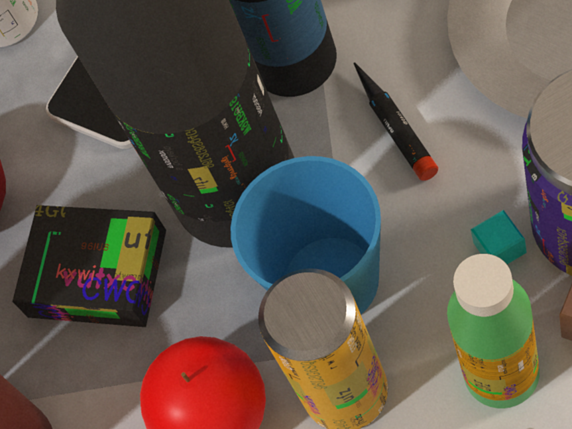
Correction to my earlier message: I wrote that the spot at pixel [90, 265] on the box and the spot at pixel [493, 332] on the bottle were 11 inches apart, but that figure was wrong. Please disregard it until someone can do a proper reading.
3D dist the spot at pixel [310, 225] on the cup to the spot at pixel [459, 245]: 3.7 inches
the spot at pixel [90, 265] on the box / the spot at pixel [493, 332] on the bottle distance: 11.3 inches
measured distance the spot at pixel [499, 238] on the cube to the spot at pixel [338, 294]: 6.2 inches
